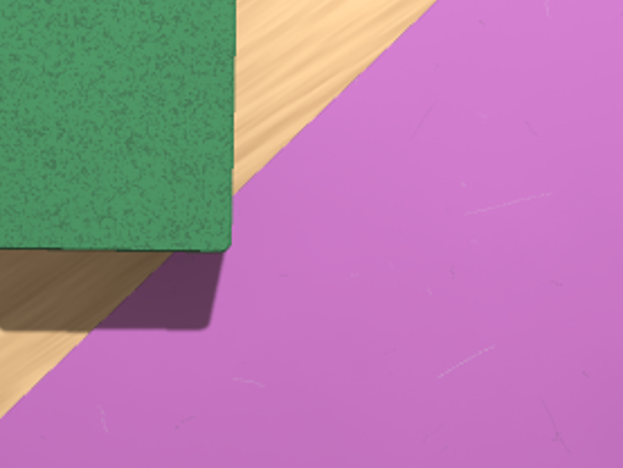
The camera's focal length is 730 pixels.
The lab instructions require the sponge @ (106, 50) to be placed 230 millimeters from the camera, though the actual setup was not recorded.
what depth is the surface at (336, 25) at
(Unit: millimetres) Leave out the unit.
237
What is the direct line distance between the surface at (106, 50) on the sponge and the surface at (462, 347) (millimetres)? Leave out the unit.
157
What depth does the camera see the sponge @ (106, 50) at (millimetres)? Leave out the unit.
197
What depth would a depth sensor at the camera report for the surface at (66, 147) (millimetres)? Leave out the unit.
202
